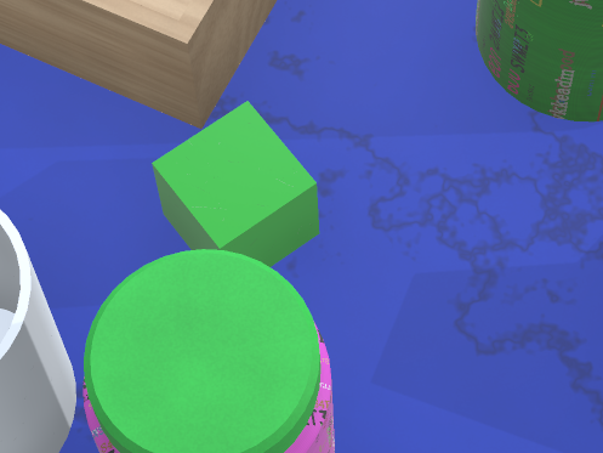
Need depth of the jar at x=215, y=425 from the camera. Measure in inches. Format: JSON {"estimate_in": 18.1}
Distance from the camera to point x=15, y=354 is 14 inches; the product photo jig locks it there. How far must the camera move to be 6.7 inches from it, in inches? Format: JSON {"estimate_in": 7.3}
